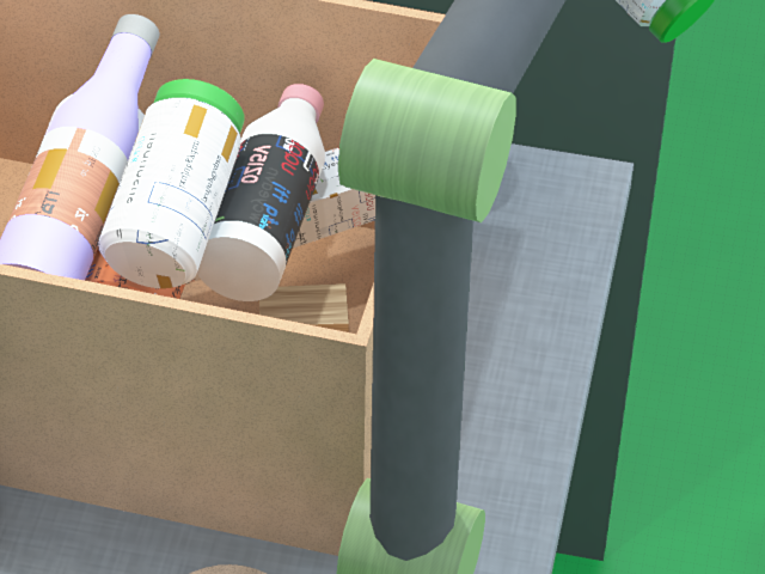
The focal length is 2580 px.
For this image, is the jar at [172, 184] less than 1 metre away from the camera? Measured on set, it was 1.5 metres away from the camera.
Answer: No.
